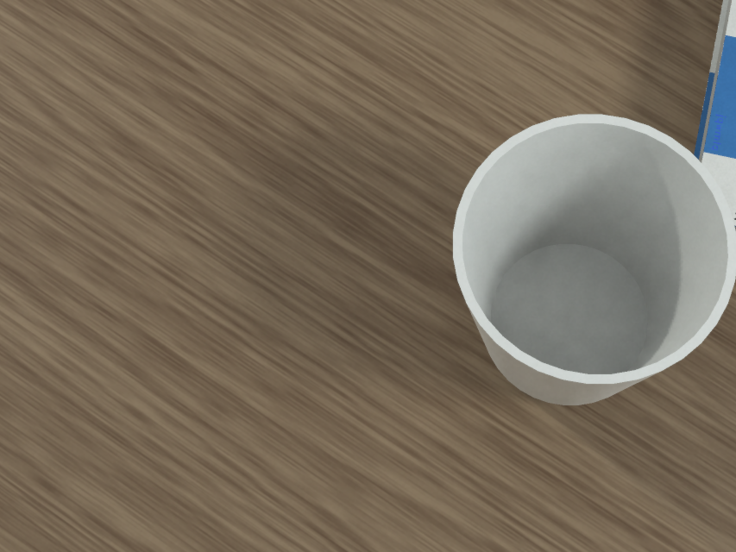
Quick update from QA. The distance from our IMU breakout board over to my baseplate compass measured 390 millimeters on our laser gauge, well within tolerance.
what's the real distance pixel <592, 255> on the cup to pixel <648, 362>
approximately 62 millimeters
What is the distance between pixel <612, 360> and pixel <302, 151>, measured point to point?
approximately 137 millimeters
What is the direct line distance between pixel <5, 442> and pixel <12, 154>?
approximately 108 millimeters
